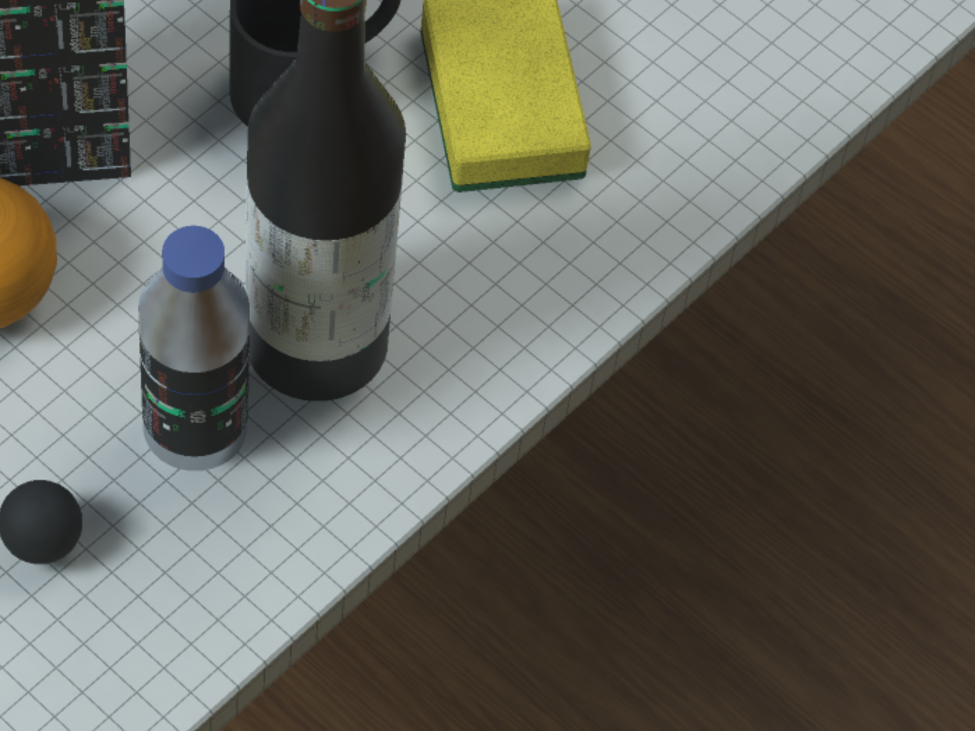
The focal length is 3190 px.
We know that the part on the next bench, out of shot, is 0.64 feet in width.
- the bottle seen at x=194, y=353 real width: 0.2 feet
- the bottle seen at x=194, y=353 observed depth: 5.1 feet
